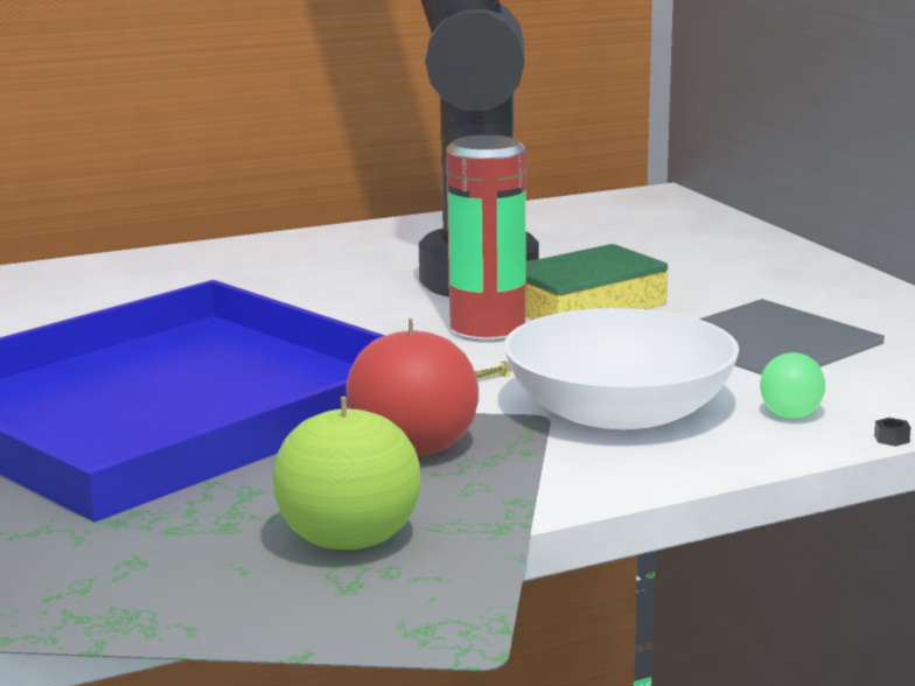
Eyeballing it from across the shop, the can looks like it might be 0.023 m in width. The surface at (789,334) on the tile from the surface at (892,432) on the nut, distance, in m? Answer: 0.184 m
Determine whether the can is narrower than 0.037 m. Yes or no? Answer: no
